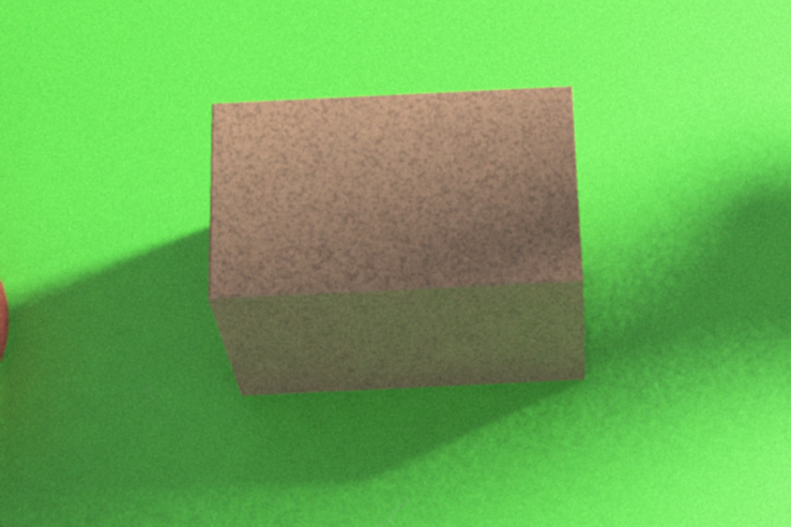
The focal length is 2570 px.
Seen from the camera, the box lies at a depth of 81 cm.
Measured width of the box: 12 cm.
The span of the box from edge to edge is 12 cm.
